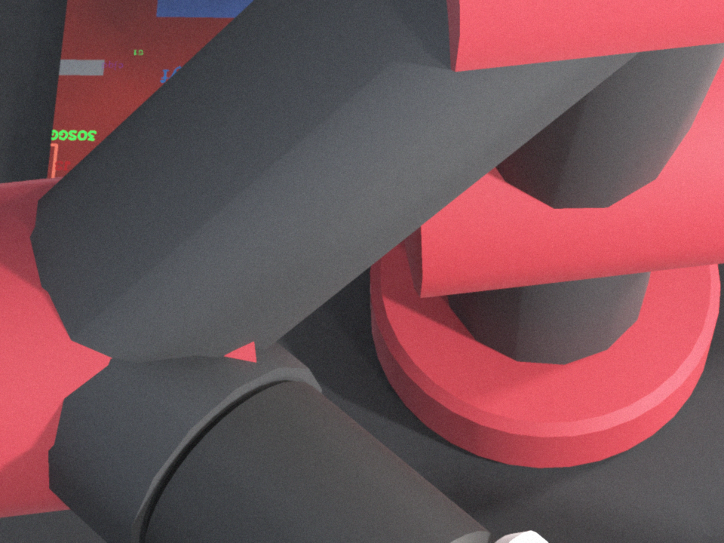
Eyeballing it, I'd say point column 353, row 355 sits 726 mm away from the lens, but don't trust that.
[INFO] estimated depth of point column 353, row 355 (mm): 876
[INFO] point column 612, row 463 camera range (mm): 850
